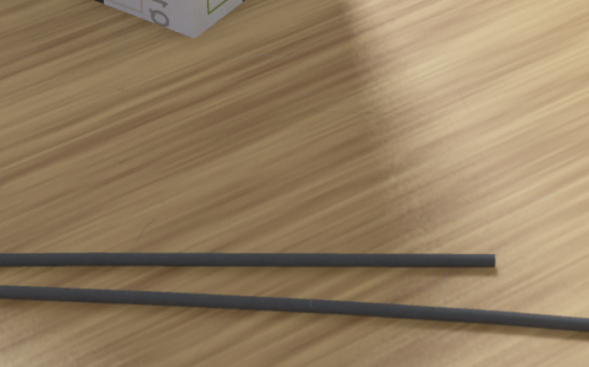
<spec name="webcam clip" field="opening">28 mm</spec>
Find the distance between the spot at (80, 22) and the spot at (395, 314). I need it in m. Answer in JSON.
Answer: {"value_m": 0.142}
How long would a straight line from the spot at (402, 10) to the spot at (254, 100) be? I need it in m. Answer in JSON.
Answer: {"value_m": 0.056}
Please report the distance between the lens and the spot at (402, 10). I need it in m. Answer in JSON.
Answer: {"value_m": 0.542}
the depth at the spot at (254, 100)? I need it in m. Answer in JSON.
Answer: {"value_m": 0.51}
